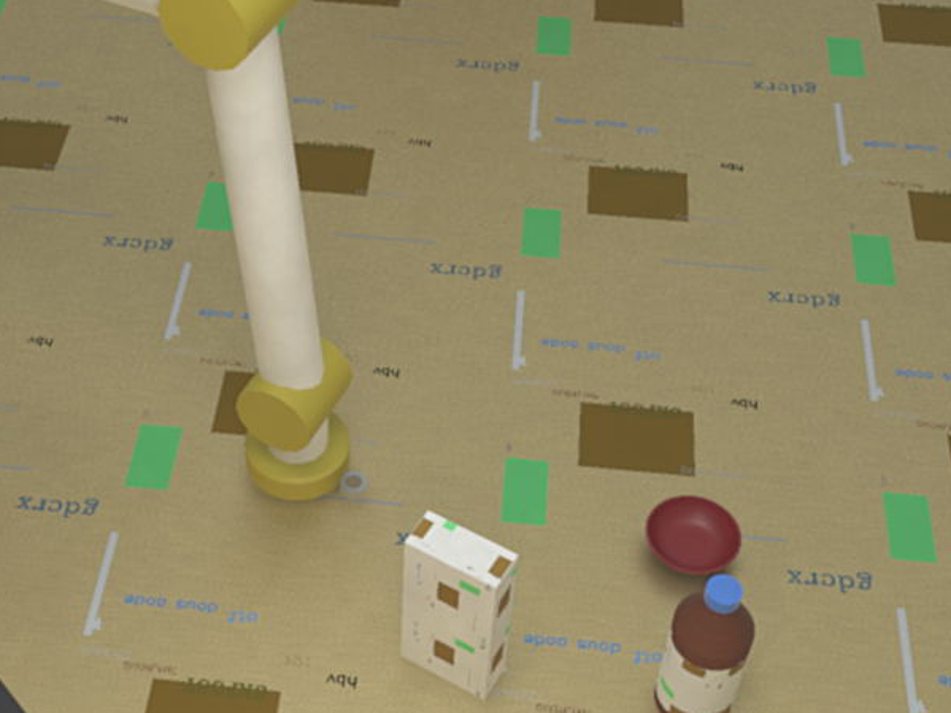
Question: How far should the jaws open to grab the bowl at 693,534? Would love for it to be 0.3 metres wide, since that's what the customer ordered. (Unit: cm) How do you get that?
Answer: Depth ≈ 157.5 cm
Opposite edges: (646, 535), (740, 535)
Apparent size = 740 − 646 = 94 px
Focal length ≈ 1610 px
Actual size = depth × apparent size / focal length = 157.5 × 94 / 1610 = 9.2 cm
